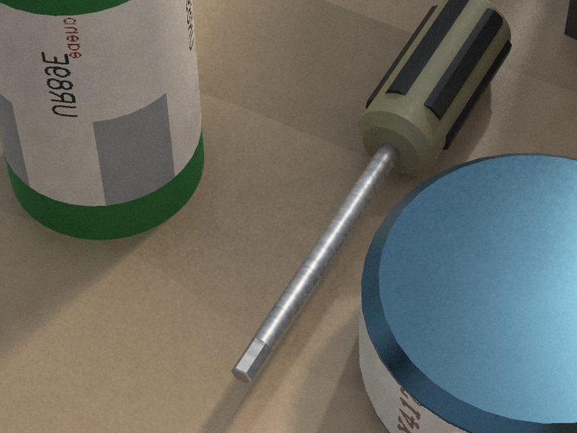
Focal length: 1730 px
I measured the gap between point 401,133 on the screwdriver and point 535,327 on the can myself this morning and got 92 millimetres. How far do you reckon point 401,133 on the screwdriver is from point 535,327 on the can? The straight-line distance between point 401,133 on the screwdriver and point 535,327 on the can is 92 millimetres.
